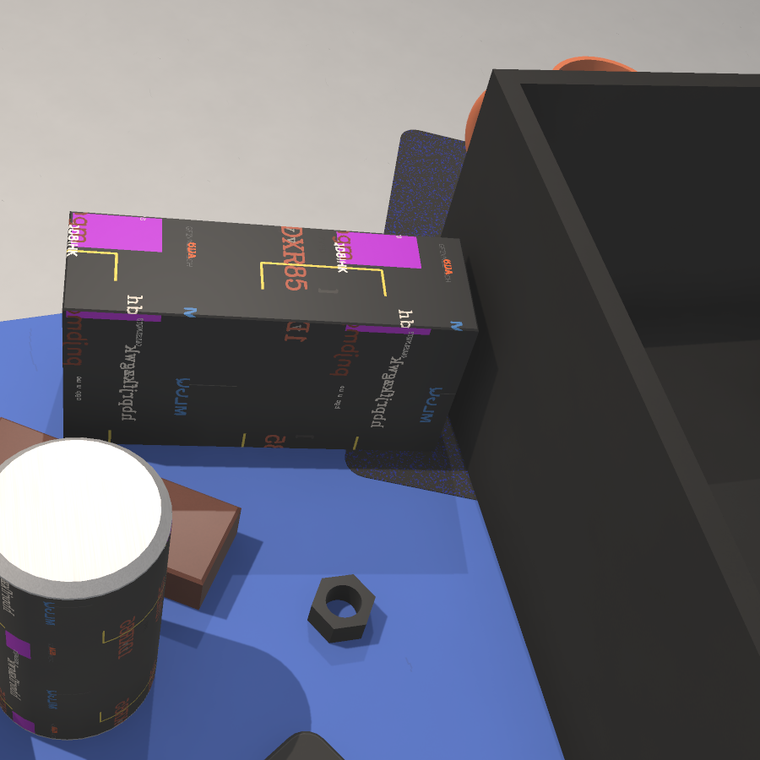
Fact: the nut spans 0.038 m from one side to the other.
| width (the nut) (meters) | 0.038 |
